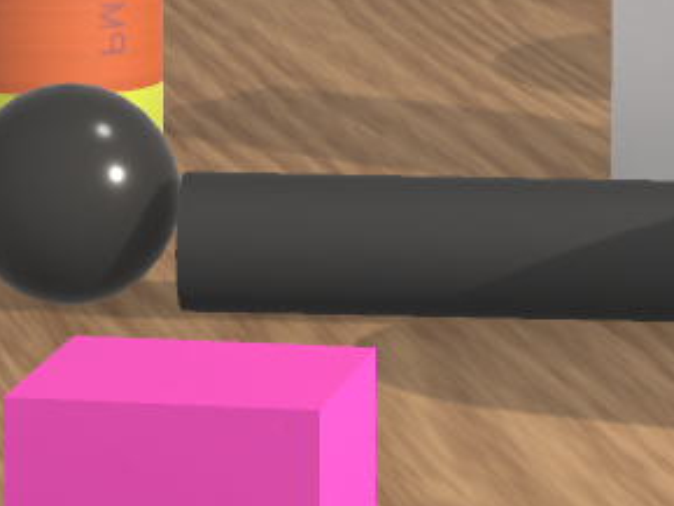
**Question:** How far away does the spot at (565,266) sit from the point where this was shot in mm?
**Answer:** 1034 millimetres.

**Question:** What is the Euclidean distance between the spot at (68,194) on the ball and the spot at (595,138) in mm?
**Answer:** 230 millimetres.

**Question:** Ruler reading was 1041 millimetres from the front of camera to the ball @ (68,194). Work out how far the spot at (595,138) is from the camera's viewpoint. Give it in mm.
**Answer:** 1247 millimetres.

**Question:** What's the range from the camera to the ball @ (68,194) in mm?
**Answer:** 1041 millimetres.

